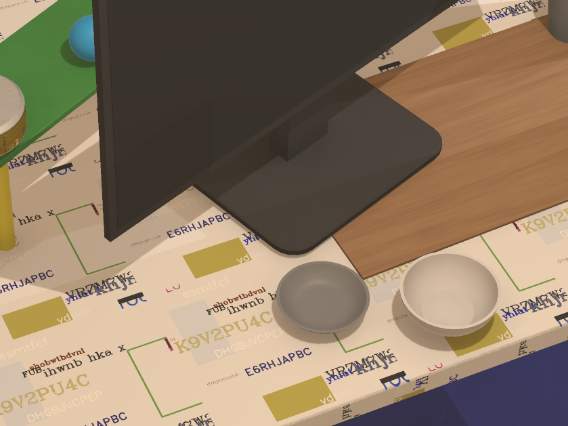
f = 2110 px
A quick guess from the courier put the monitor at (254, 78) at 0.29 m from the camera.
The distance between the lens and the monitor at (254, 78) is 1.87 m.
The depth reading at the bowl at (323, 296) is 1.92 m.
